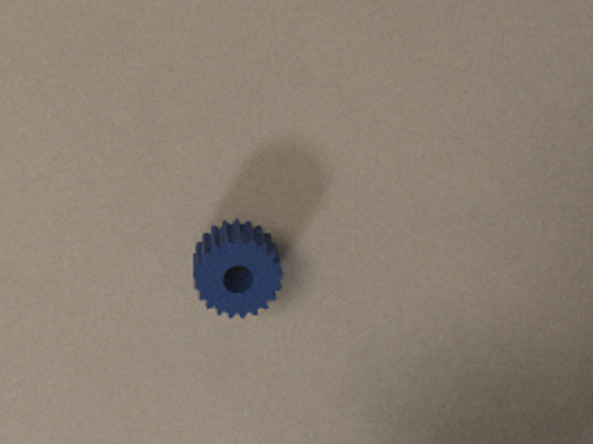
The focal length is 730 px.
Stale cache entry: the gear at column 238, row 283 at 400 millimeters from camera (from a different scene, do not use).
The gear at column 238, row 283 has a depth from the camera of 240 millimeters.
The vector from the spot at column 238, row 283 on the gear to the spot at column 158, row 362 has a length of 47 millimeters.
